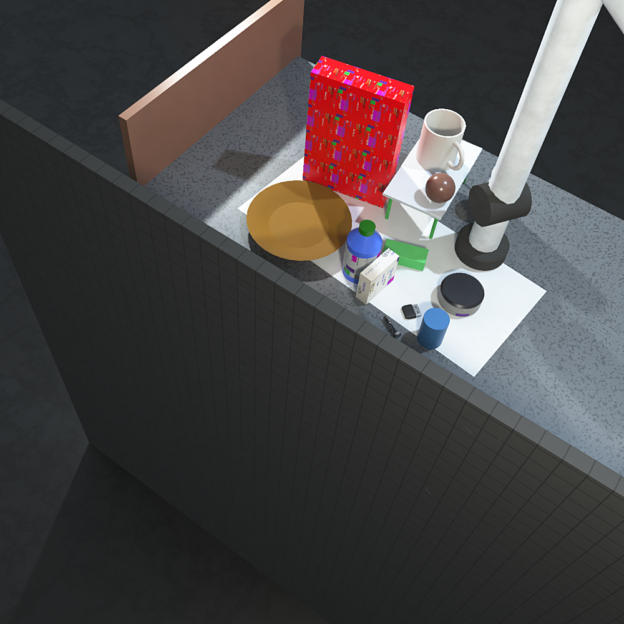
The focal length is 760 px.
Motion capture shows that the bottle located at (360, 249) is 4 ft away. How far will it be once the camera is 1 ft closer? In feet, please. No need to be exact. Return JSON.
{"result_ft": 3}
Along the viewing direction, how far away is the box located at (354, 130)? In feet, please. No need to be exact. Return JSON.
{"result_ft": 4}
